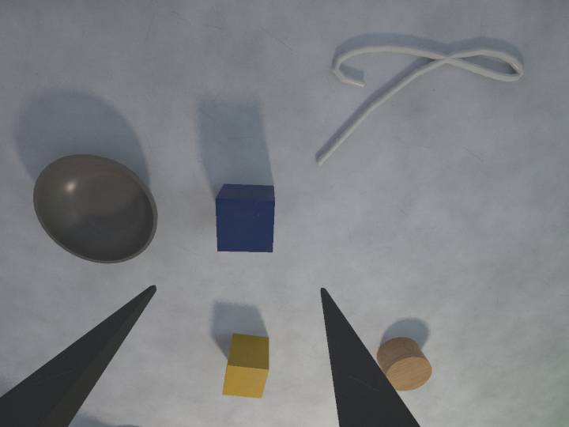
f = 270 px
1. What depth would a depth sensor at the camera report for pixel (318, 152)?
Around 10.1 in
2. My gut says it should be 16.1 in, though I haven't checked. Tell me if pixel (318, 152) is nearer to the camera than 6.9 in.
No
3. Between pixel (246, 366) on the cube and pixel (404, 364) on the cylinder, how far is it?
Around 7.3 in
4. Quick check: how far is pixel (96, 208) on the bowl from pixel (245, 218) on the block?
Around 6 in
